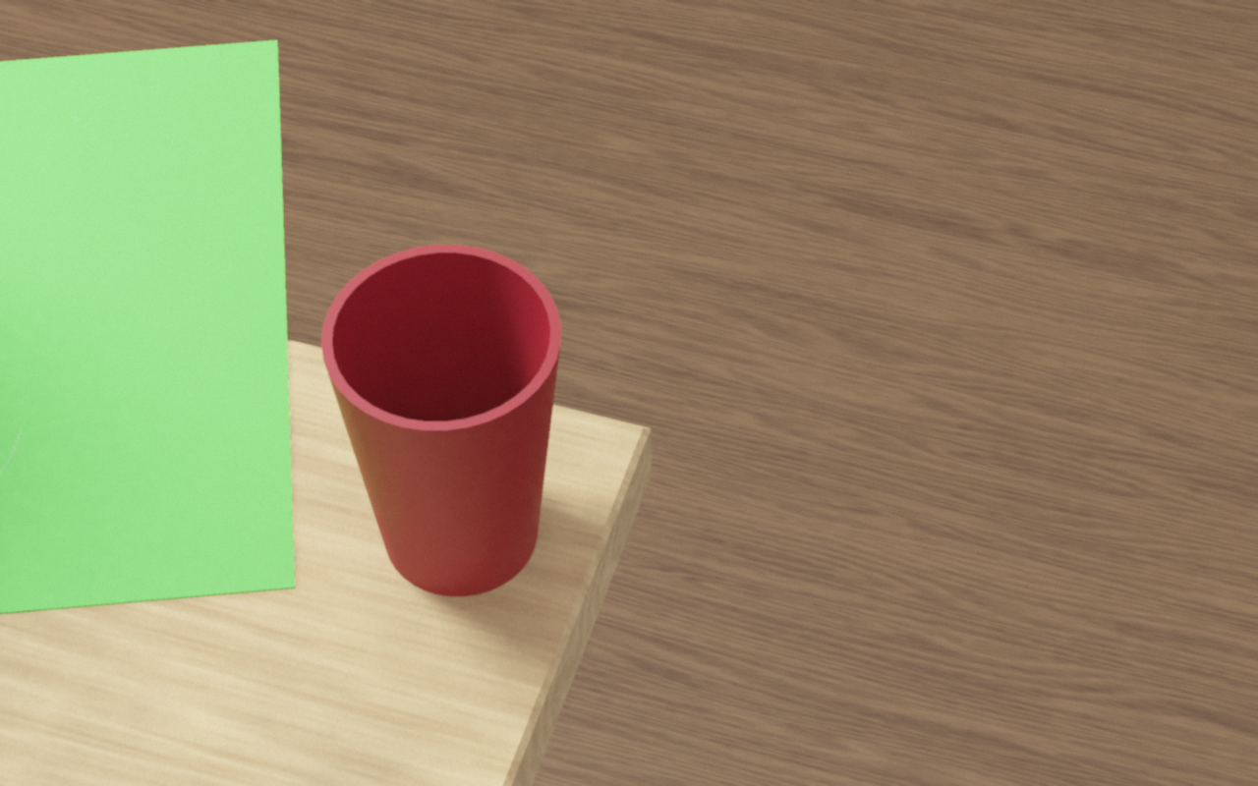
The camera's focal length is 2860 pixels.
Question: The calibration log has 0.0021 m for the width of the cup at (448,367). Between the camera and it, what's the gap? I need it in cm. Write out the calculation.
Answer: 0.0021 m can't be right, so I'll go by the picture.
Actual size ~ 6.1 cm
Opposite edges: (354, 451), (555, 385)
Size in the image = sqrt((555 - 354)**2 + (451 - 385)**2) = 212 px
Depth = focal length * actual size / size in the image = 2860 * 6.1 / 212 = 82.3 cm
